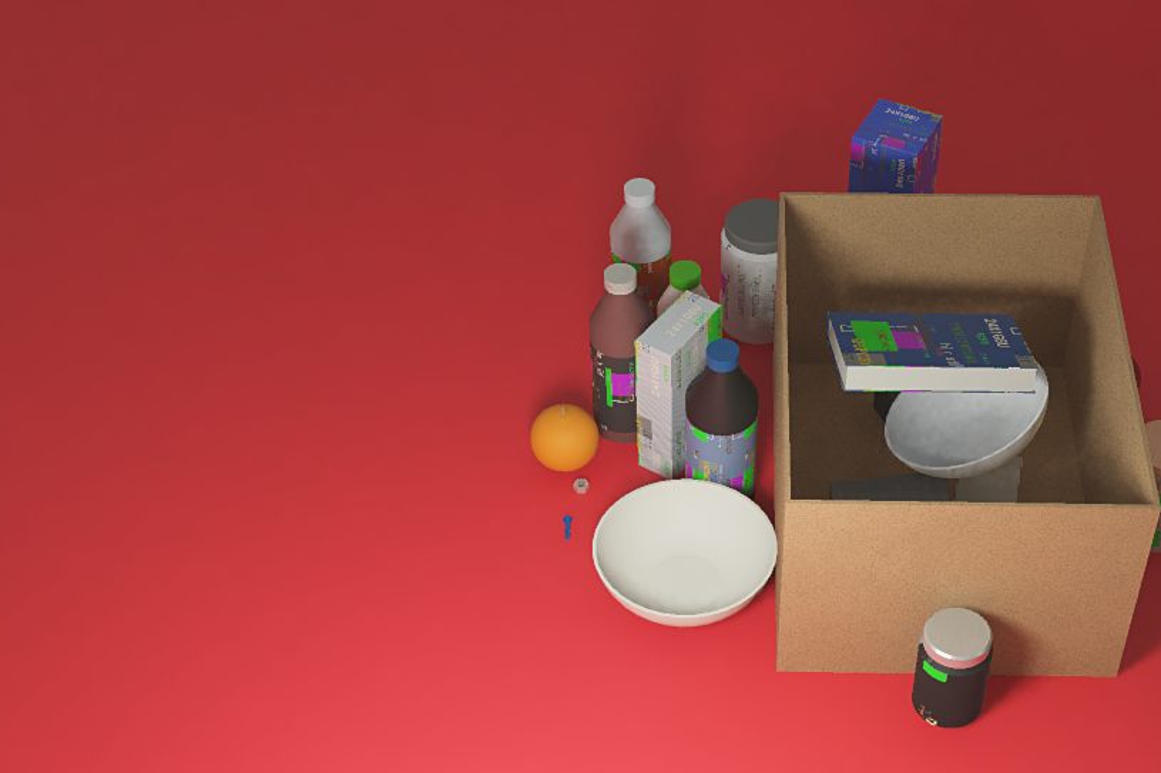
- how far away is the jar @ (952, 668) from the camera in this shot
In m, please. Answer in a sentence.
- In camera coordinates, the jar @ (952, 668) has a depth of 1.61 metres.
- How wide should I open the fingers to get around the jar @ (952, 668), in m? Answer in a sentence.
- The width across the jar @ (952, 668) works out to 0.06 metres.
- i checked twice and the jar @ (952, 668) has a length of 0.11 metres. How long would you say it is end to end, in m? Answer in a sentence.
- The span of the jar @ (952, 668) along its longest direction is 0.11 metres.
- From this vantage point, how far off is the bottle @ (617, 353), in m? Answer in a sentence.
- Measured from the camera, the bottle @ (617, 353) is 1.87 metres away.
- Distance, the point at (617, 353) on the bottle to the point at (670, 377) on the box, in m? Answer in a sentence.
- The Euclidean distance from the point at (617, 353) on the bottle to the point at (670, 377) on the box measures 0.08 metres.
